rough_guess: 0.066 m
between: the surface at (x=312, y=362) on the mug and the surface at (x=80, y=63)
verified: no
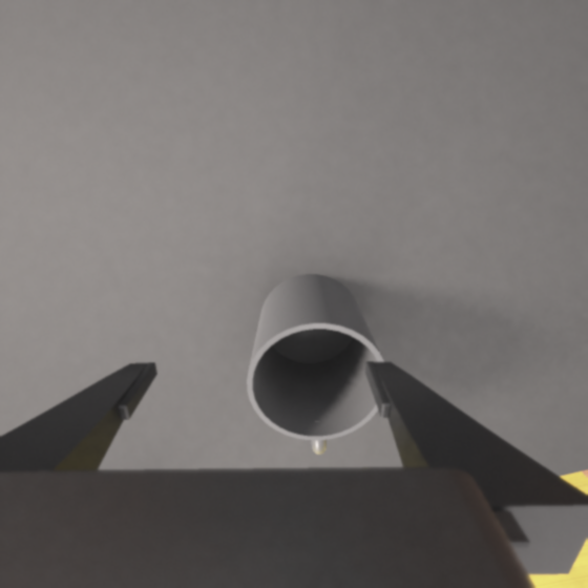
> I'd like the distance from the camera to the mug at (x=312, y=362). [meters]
I'd say 0.267 m.
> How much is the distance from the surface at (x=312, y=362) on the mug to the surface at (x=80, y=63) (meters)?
Looks like 0.25 m.
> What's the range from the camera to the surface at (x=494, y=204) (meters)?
It's roughly 0.225 m from the lens.
